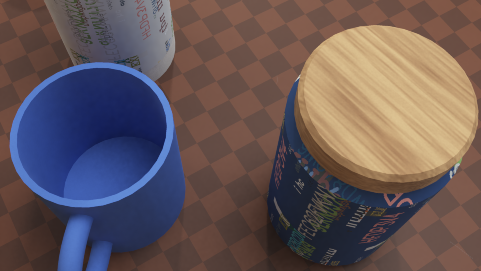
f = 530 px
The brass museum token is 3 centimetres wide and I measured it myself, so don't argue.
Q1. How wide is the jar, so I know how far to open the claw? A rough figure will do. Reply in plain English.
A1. Edge to edge, the jar spans 7 centimetres.

